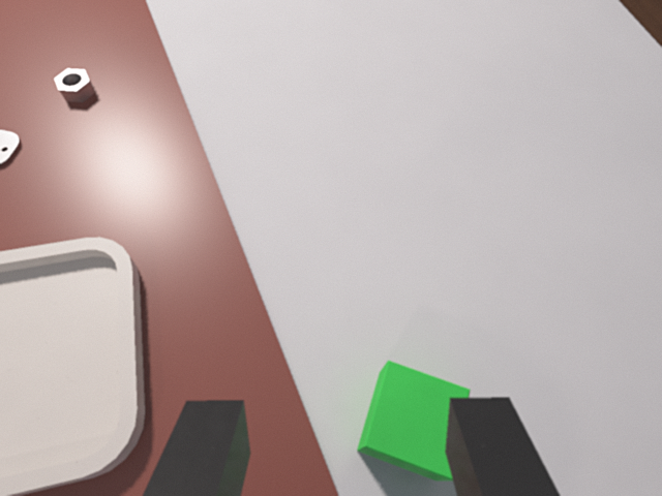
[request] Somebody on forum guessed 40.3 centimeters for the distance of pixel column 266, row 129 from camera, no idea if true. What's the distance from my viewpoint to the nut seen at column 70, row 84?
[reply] 29.7 centimeters
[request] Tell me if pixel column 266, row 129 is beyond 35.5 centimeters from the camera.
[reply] No
